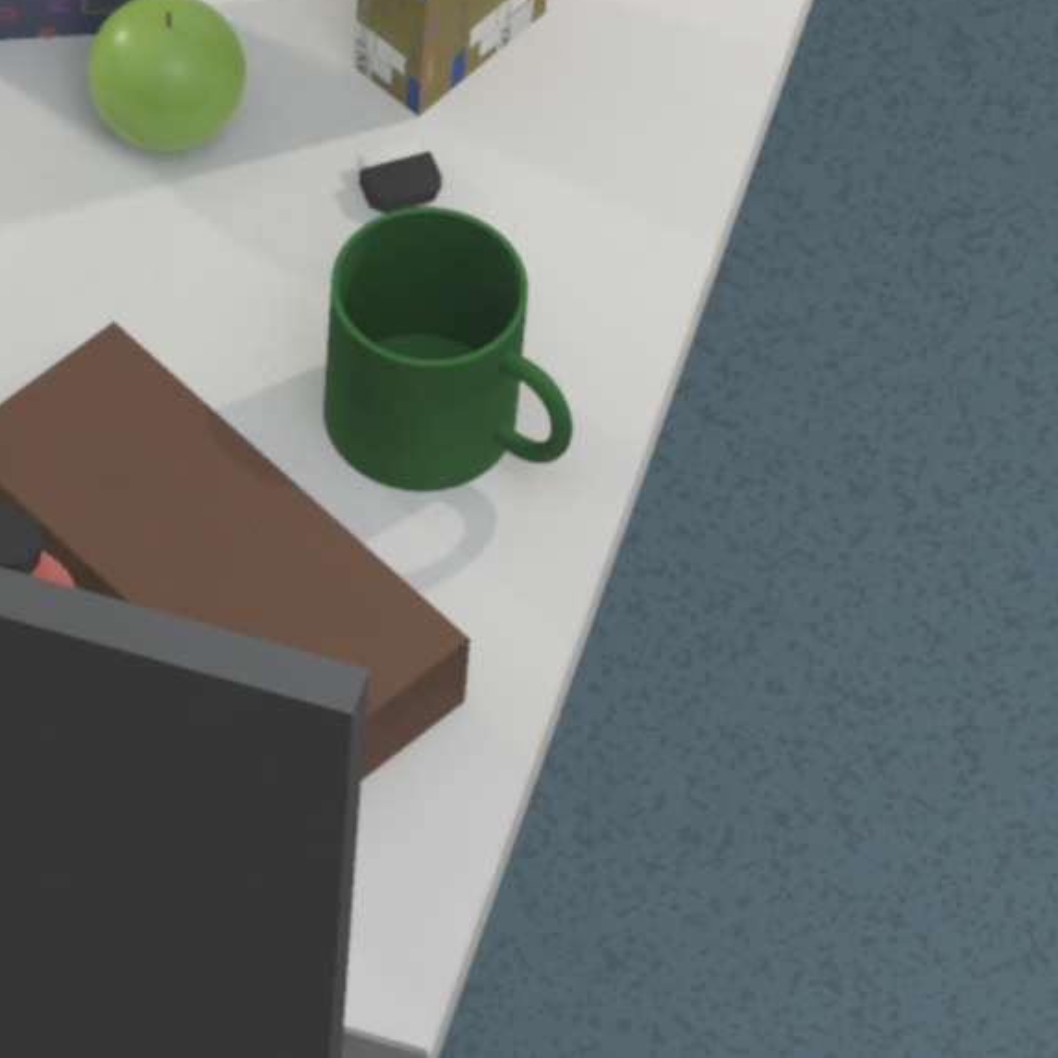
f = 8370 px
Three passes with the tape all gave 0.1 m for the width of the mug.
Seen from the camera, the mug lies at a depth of 4 m.
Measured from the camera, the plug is 4 m away.
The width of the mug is 0.1 m.
